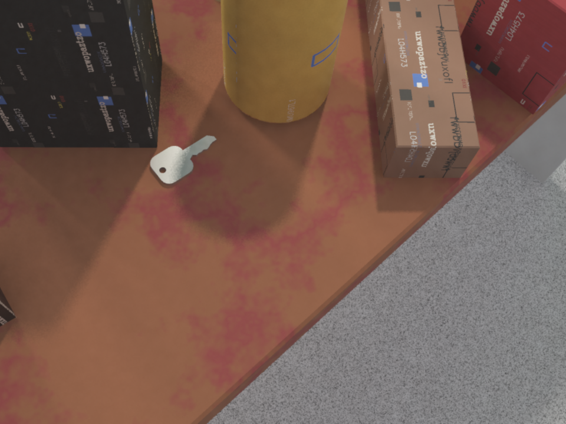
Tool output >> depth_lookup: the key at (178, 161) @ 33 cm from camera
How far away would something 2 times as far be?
66 cm
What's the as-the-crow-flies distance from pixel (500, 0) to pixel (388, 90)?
7.1 cm
